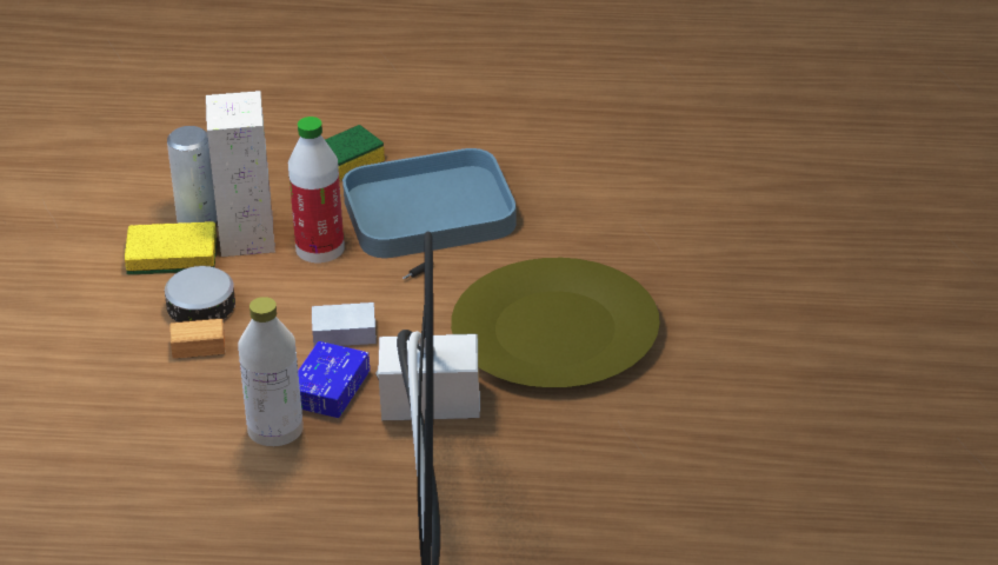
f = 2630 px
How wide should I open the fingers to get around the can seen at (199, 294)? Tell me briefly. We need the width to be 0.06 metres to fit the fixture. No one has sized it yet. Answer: The can seen at (199, 294): about 0.08 metres.
